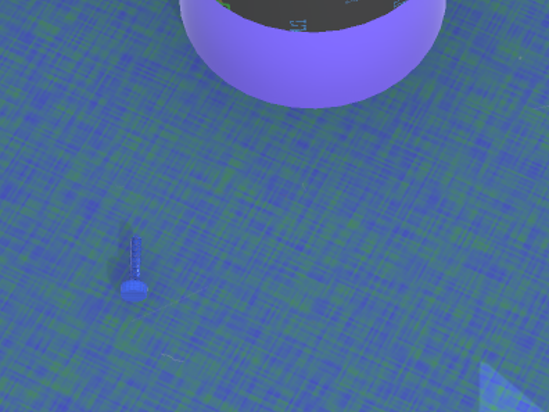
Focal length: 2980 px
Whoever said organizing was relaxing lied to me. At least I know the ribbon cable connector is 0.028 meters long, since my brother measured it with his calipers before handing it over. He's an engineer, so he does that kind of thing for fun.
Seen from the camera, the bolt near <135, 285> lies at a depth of 0.796 meters.
